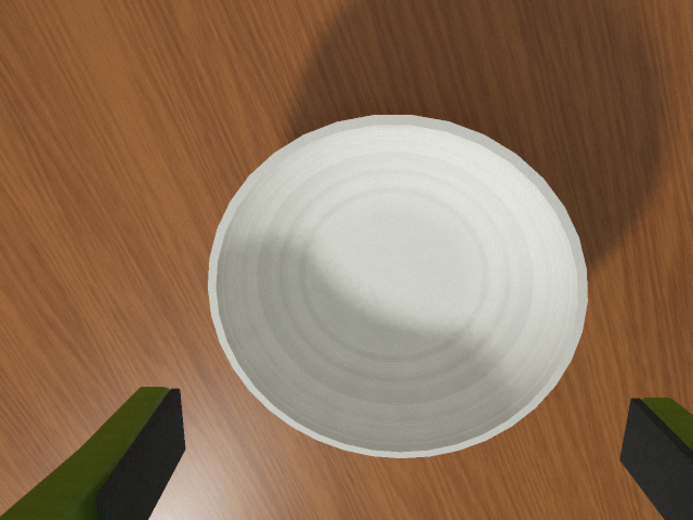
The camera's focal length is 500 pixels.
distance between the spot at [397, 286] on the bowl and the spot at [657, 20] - 0.12 metres.
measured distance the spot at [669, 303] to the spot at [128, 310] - 0.22 metres.
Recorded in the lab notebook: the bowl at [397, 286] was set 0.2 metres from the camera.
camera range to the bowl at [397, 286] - 0.2 metres.
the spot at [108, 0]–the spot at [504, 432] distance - 0.23 metres.
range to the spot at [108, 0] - 0.18 metres.
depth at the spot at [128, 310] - 0.22 metres.
